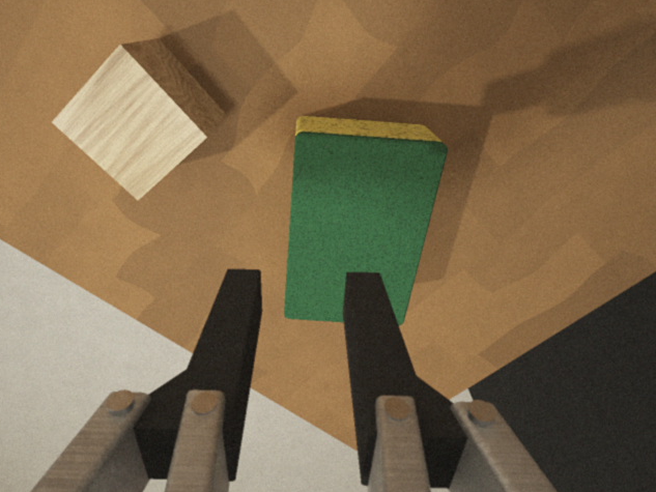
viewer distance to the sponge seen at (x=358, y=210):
0.208 m
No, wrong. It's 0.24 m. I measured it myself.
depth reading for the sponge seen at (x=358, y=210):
0.24 m
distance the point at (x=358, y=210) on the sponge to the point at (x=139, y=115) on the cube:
0.128 m
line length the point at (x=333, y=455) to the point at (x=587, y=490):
1.836 m
